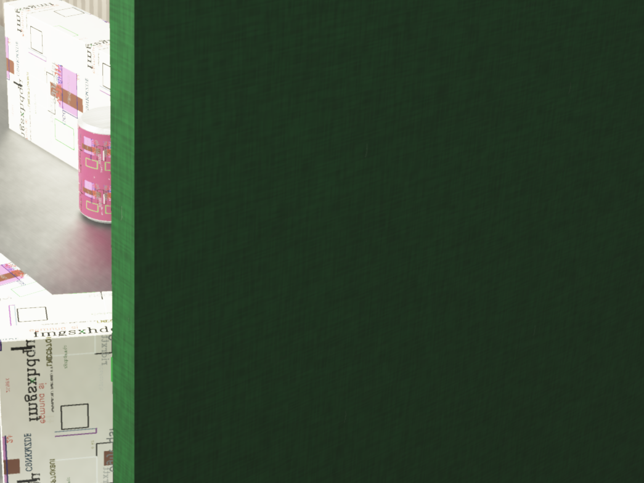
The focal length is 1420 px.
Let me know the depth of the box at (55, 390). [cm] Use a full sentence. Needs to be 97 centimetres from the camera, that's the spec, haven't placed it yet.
The z-distance from the camera to the box at (55, 390) is 102.6 centimetres.

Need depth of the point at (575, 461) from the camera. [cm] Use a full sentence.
The point at (575, 461) is at a depth of 109.2 centimetres.

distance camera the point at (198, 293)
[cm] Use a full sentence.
The distance between the lens and the point at (198, 293) is 74.5 centimetres.

